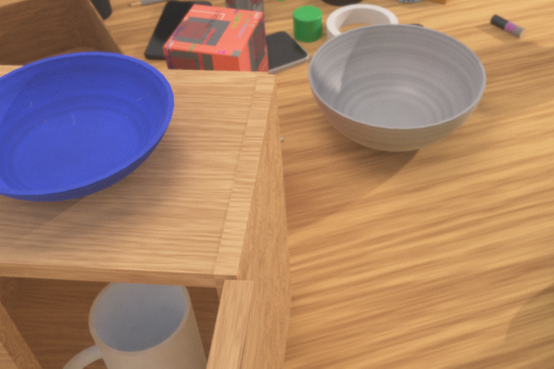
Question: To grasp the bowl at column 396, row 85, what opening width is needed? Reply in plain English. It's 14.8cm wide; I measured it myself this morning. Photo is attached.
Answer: 14.8cm wide.

